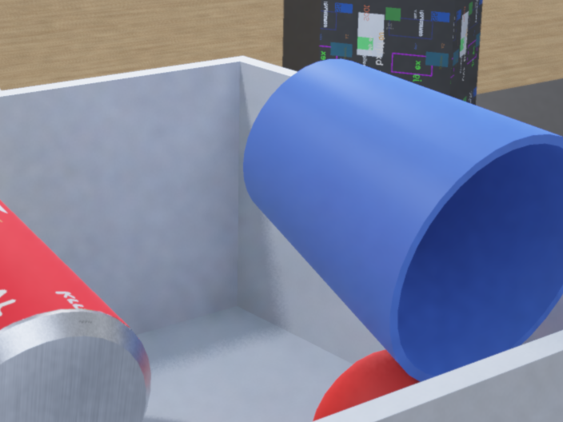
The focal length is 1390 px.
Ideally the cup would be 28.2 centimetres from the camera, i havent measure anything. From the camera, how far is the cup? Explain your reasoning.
Actual size ≈ 7.5 cm
Edges: (325, 282), (508, 118)
Size in the image = √((508 - 325)² + (282 - 118)²) = 246 px
Distance from the camera = focal length × actual size / size in the image = 1390 × 7.5 / 246 = 42.4 cm
